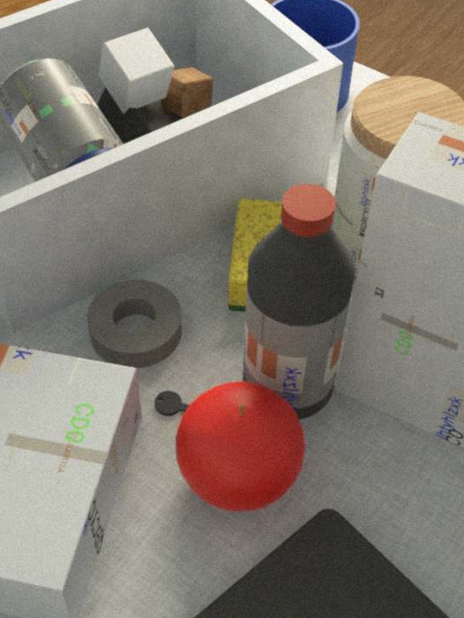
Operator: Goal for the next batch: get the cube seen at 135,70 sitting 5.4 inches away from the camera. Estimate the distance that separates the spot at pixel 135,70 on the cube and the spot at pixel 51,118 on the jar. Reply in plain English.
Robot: It's about 3.5 inches.
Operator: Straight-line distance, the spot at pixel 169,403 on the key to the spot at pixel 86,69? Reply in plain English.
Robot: Roughly 13 inches in a straight line.
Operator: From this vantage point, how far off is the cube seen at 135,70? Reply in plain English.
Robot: I'd estimate 27.4 inches.
